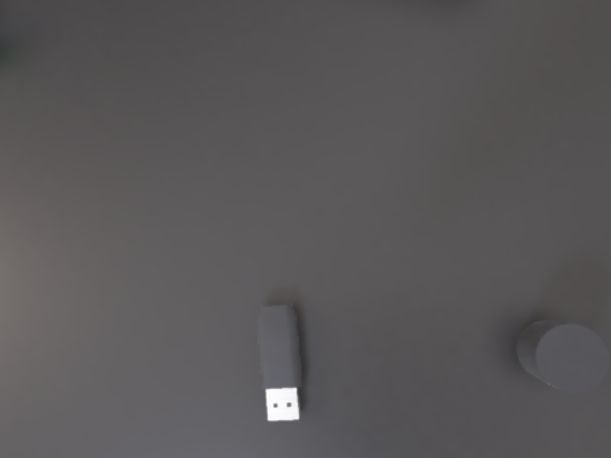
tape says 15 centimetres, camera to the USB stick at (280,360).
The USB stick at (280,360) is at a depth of 15 centimetres.
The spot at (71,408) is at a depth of 16 centimetres.
